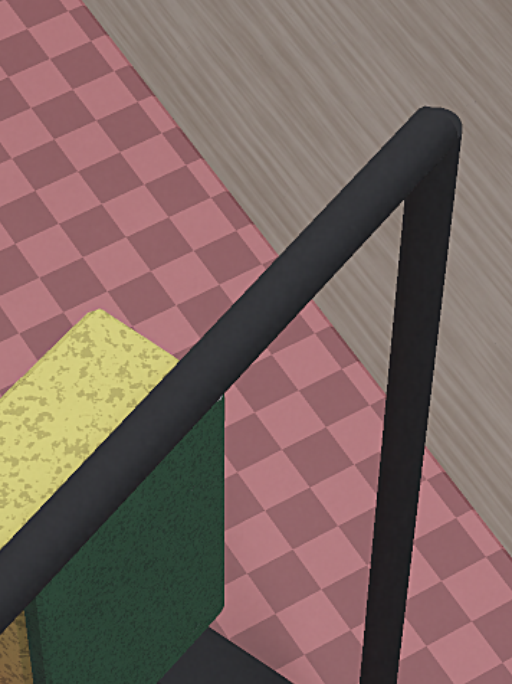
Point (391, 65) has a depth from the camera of 221cm.
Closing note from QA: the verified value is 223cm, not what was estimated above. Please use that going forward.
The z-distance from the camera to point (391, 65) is 223cm.
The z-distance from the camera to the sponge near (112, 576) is 55cm.
